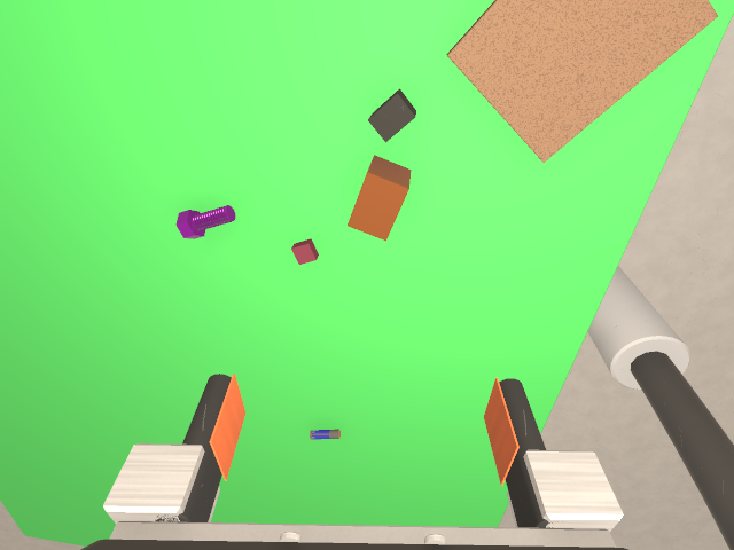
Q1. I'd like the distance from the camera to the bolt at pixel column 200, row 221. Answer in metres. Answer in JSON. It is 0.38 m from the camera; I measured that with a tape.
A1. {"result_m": 0.38}

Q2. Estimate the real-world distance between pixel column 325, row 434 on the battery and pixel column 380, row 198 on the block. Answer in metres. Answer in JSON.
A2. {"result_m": 0.352}

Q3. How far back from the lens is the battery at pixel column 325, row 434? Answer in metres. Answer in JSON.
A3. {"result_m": 0.531}

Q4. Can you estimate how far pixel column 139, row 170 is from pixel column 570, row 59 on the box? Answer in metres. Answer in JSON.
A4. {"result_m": 0.373}

